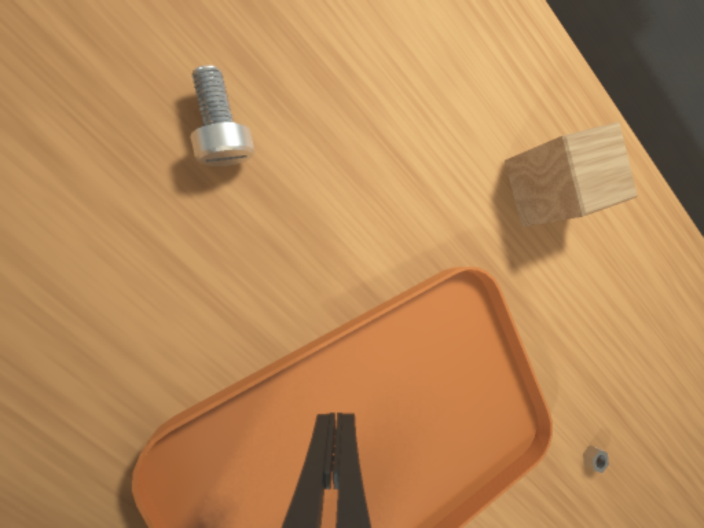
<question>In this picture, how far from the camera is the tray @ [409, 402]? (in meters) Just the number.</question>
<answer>0.23</answer>
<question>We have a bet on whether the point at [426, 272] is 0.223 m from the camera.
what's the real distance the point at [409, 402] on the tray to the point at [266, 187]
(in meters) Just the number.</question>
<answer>0.163</answer>
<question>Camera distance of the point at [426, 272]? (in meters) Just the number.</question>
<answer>0.241</answer>
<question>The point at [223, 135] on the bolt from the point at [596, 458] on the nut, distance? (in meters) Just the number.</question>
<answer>0.346</answer>
